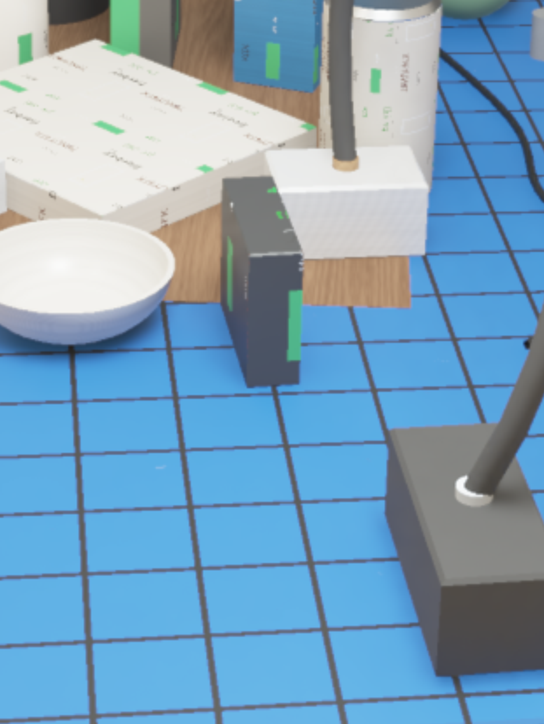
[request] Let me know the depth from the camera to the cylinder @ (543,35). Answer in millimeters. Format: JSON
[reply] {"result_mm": 1528}
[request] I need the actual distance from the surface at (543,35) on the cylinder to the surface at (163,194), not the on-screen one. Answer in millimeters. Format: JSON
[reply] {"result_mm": 355}
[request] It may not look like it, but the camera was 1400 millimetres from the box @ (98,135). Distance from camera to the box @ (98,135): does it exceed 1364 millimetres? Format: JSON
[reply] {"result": true}
